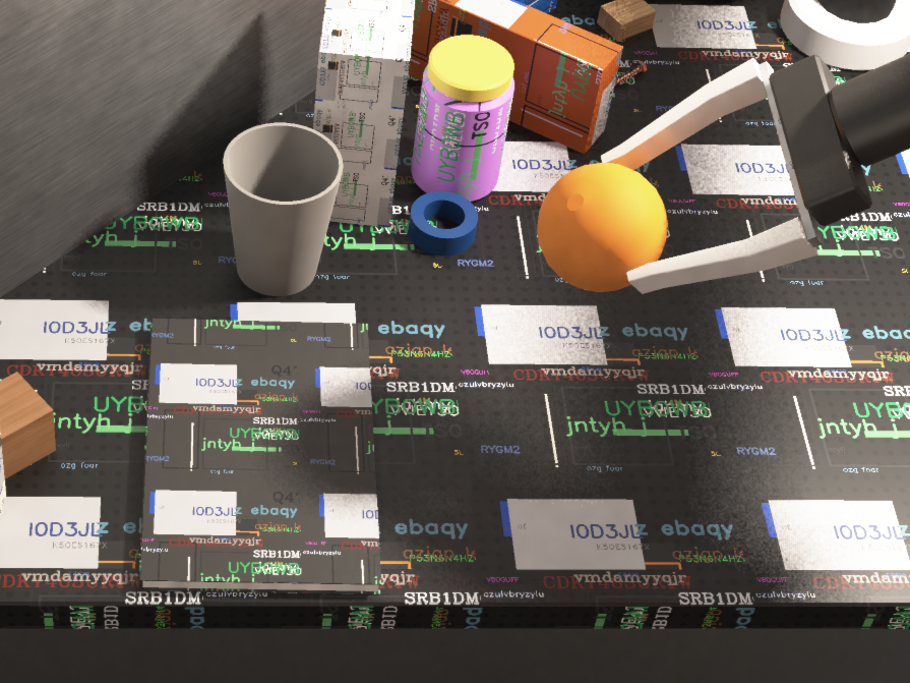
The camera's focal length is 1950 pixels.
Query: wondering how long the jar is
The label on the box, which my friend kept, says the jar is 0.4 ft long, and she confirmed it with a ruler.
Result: 0.4 ft
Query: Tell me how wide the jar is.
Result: 0.2 ft
